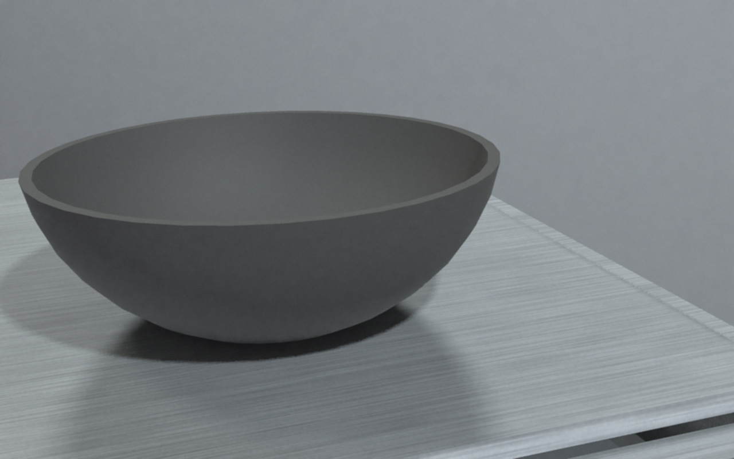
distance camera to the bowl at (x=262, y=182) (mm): 338
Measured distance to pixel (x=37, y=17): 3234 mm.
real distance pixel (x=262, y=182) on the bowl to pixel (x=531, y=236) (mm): 84
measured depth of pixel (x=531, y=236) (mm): 349
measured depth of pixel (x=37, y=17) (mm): 3234
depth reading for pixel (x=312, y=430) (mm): 230
